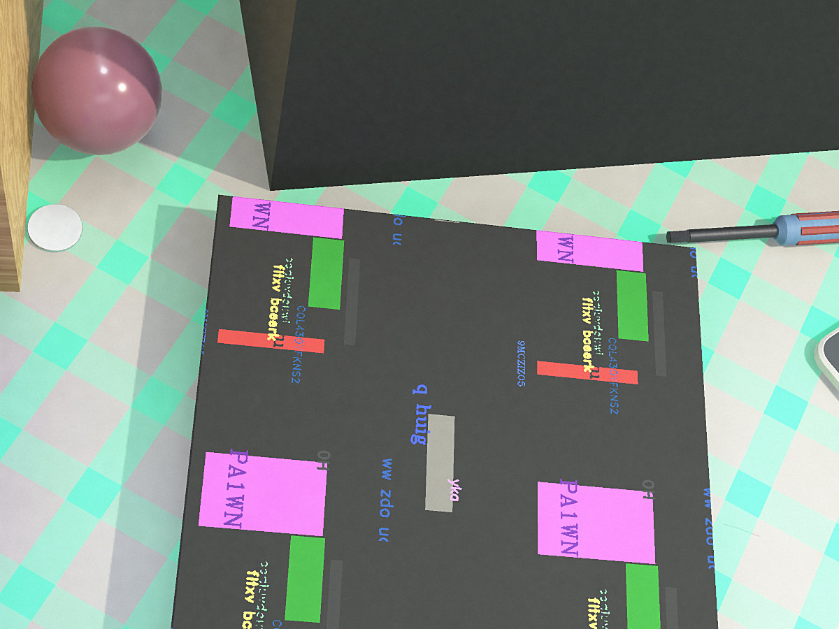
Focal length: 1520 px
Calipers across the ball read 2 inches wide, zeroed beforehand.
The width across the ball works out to 2 inches.
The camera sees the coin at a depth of 24 inches.
